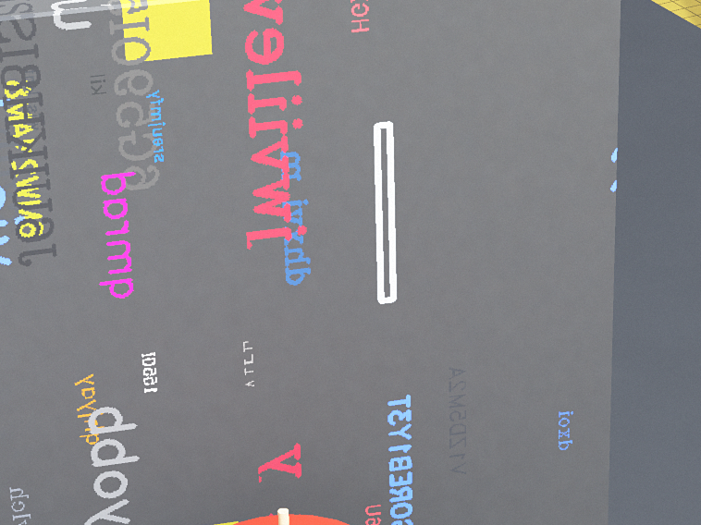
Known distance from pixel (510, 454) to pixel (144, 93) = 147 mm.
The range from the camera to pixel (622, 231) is 908 mm.
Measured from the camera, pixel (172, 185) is 621 mm away.
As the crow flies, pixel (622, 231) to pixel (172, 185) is 320 mm.
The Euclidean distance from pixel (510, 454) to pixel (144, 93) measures 147 mm.
